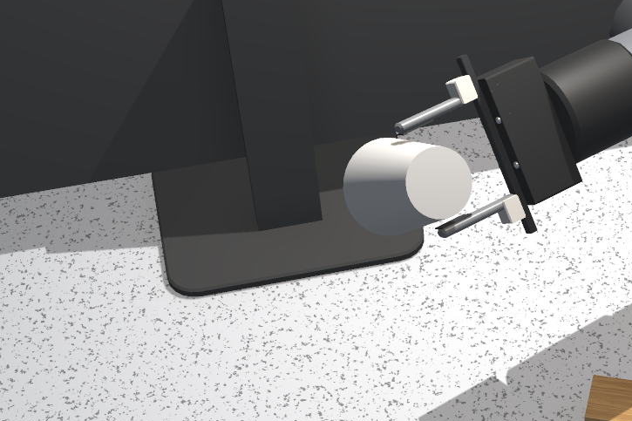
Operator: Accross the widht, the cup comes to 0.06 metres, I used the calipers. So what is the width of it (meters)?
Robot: 0.06 metres
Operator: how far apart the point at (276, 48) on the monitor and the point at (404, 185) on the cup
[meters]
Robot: 0.25 metres
